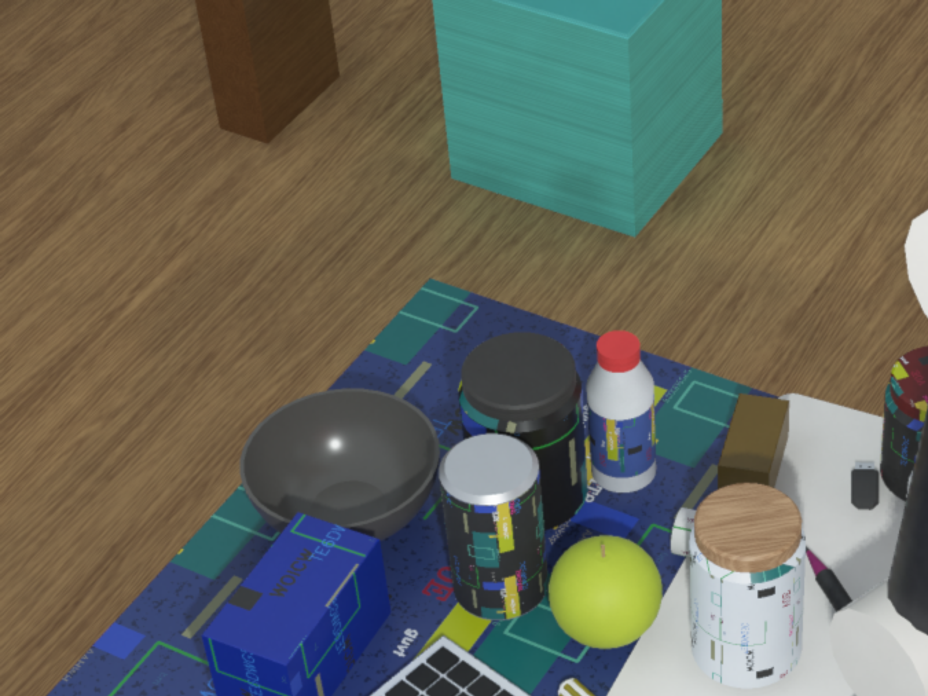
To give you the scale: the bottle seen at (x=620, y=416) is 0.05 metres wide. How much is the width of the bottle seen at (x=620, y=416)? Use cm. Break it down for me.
True size = 5.0 cm (your figure)
Answer: 5.0 cm
